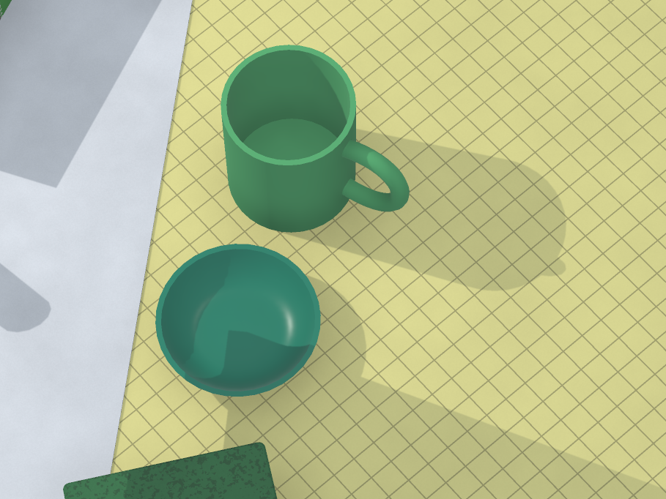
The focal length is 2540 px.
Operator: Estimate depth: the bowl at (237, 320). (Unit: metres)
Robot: 1.35 m
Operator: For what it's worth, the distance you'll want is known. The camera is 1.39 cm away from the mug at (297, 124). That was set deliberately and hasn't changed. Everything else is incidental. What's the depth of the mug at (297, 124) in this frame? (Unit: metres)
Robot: About 1.39 m, going by the photo. Is 1.39 cm a typo?
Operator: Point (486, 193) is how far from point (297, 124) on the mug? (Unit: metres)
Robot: 0.11 m
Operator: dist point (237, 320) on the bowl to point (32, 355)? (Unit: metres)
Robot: 0.11 m
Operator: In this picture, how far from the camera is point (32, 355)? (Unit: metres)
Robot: 1.34 m
